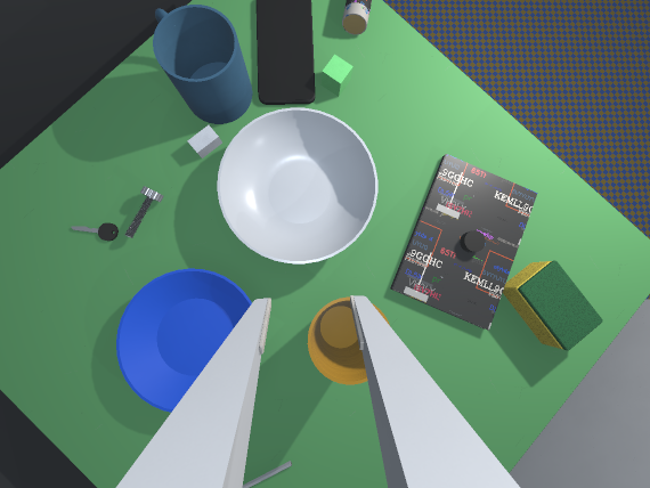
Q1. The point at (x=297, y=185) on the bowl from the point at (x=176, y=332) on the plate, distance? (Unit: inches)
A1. 9 in.

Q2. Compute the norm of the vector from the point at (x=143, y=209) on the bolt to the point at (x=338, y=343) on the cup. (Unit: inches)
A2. 11 in.

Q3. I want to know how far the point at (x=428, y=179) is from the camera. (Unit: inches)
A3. 16 in.

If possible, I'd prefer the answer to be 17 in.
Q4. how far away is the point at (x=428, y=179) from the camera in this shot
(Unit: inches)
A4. 16 in.

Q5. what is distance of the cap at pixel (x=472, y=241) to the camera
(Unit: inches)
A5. 15 in.

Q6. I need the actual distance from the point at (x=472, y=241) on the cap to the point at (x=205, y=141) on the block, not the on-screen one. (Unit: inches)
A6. 14 in.

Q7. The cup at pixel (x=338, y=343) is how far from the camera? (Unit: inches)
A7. 15 in.

